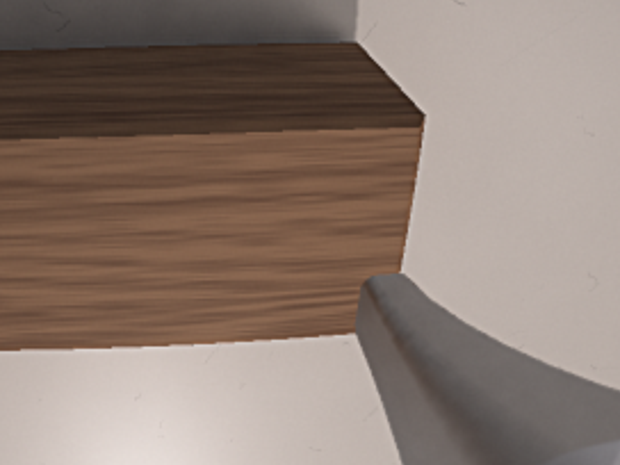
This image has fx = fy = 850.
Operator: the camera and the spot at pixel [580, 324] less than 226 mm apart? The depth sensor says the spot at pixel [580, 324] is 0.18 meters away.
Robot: Yes
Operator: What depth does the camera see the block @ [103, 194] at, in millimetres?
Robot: 101 mm
